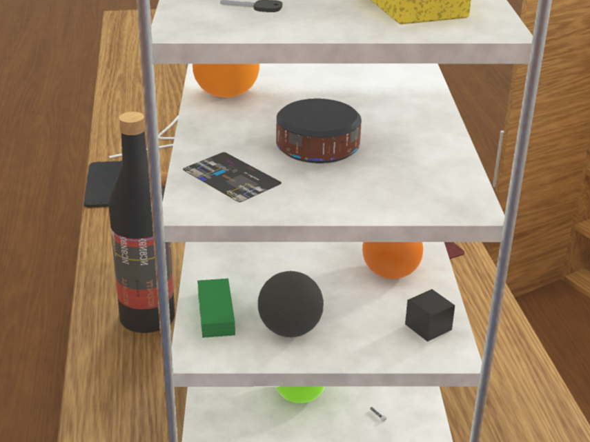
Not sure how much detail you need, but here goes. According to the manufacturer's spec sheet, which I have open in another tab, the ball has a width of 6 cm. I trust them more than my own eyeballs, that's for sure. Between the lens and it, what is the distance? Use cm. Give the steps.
Physical span = 6.0 cm (as stated)
Opposite edges: (257, 304), (323, 304)
Span in pixels = 323 - 257 = 66 px
Focal length ≈ 910 px
Distance from the camera = focal length * physical span / span in pixels = 910 * 6.0 / 66 = 82.7 cm
